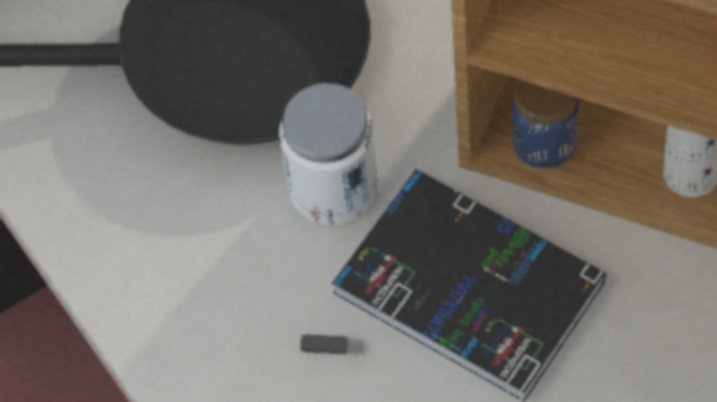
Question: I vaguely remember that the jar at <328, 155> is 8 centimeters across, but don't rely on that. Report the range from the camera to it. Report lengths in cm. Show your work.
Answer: True size ≈ 7.9 cm
Endpoints: (284, 159), (372, 148)
Size in the image = √((372 − 284)² + (159 − 148)²) = 89 px
Focal length ≈ 2510 px
Depth = focal length × true size / size in the image = 2510 × 7.9 / 89 = 222.8 cm
